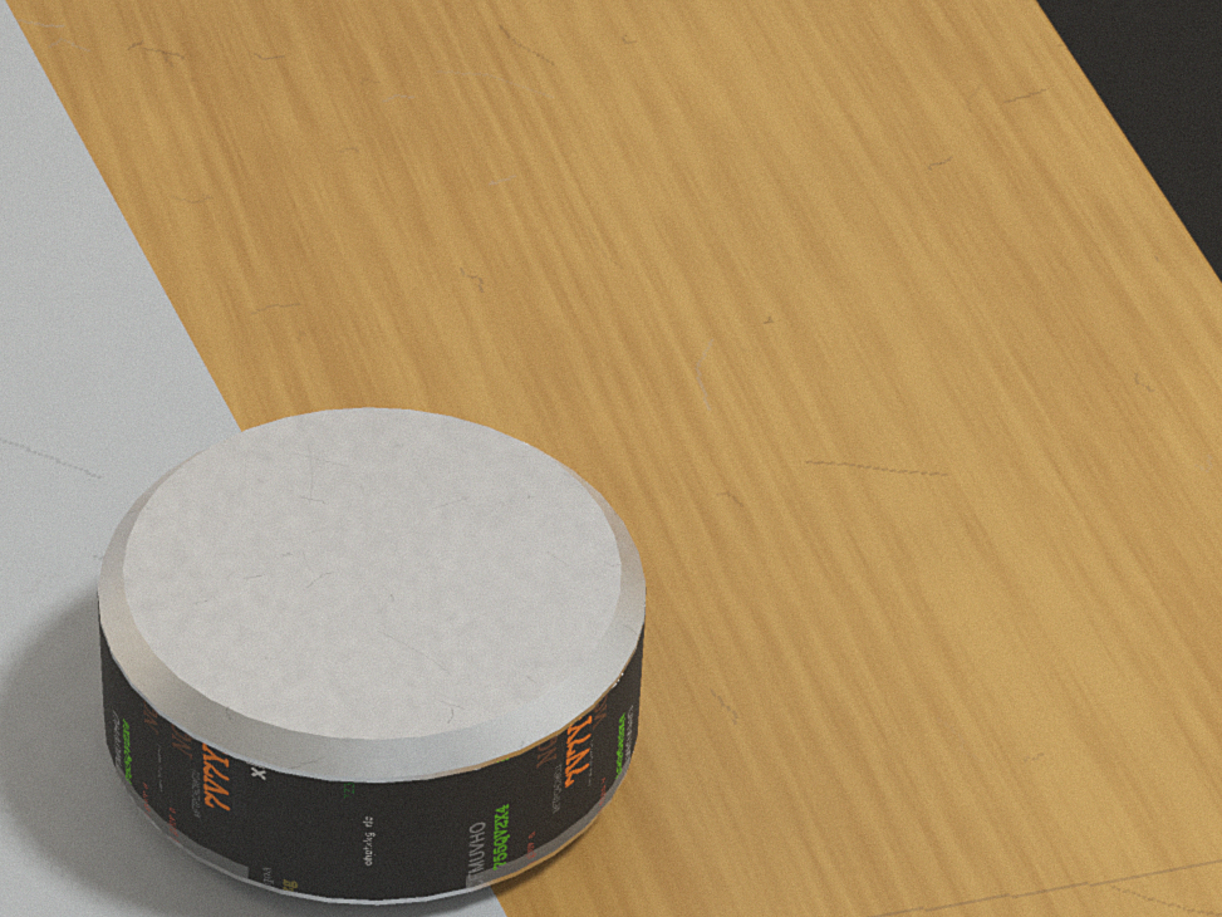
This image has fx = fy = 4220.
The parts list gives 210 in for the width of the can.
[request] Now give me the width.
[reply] That 210 in doesn't fit this picture. I'd estimate 3.3 in.
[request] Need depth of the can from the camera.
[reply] 25.1 in
